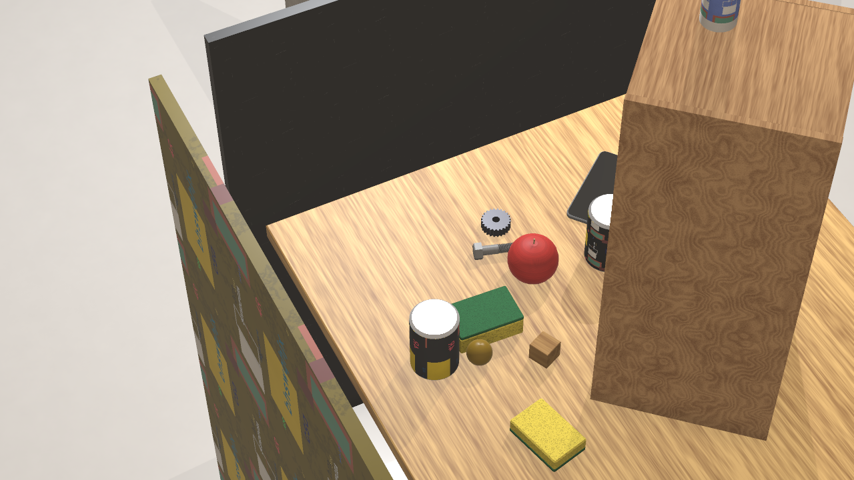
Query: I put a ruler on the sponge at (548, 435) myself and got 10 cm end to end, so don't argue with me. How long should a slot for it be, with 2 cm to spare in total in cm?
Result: 12
